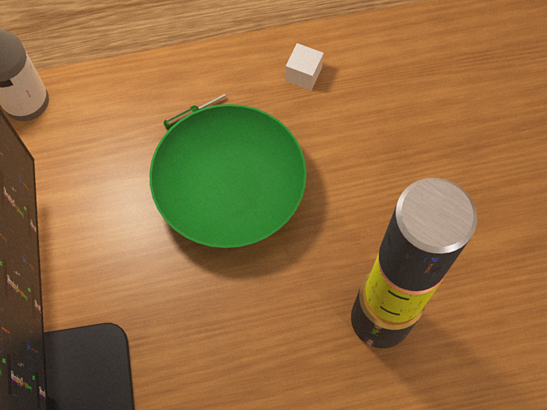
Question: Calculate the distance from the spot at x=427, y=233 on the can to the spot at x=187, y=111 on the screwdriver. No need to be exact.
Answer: 51 cm.

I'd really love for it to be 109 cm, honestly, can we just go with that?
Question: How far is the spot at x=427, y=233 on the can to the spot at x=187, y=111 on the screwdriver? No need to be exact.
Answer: 51 cm.

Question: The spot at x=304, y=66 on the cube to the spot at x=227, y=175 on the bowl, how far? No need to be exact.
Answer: 18 cm.

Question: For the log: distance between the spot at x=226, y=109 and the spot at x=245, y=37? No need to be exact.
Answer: 15 cm.

